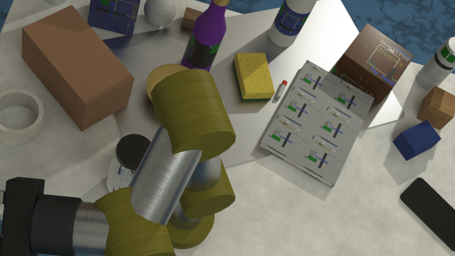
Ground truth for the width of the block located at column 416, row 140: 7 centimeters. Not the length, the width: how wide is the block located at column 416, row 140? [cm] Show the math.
Physical size ≈ 7.0 cm (your figure)
Answer: 7.0 cm
